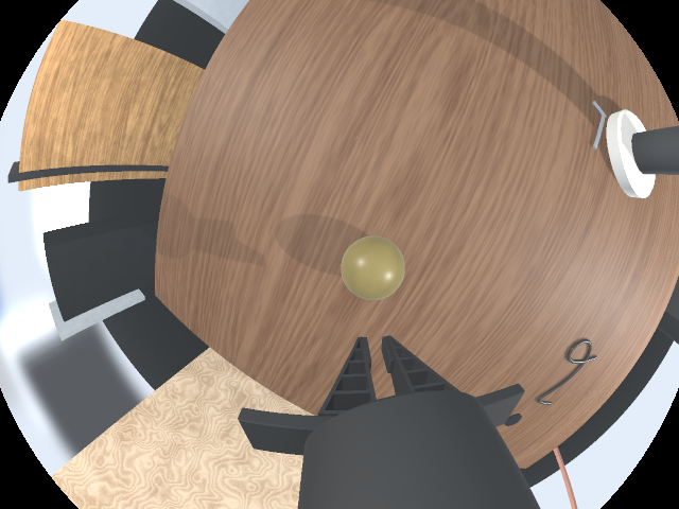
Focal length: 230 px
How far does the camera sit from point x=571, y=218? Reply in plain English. Point x=571, y=218 has a depth from the camera of 4.6 in.
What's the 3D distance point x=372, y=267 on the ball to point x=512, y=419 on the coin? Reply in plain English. In the real scene, point x=372, y=267 on the ball and point x=512, y=419 on the coin are separated by 10.9 in, point to point.
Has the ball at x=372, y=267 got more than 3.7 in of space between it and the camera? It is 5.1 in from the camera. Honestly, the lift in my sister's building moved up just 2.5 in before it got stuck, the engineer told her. Yes
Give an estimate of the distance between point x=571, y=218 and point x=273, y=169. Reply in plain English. The Euclidean distance from point x=571, y=218 to point x=273, y=169 measures 10.3 in.
